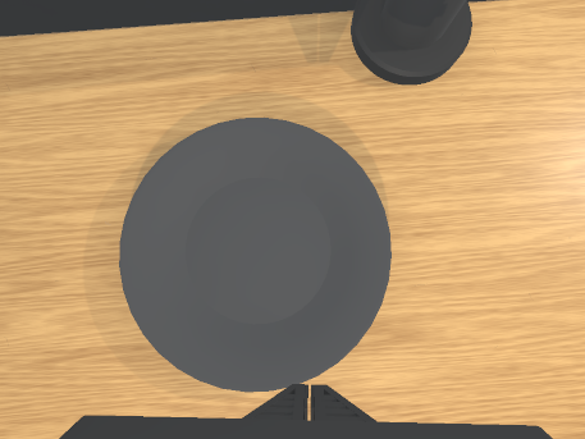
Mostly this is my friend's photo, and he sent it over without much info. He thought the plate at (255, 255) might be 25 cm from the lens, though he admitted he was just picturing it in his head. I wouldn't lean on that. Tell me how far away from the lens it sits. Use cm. 32.9
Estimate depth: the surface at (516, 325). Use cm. 32.7
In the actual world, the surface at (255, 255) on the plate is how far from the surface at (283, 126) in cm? 9.6
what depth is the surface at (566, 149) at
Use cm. 33.5
